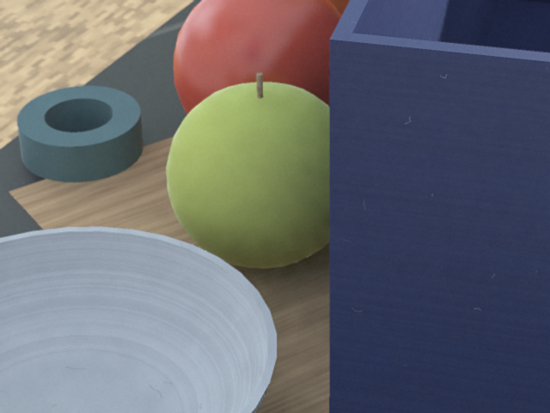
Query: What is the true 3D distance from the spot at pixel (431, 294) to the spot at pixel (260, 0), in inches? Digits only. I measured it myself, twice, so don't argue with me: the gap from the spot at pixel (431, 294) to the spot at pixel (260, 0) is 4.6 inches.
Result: 4.6
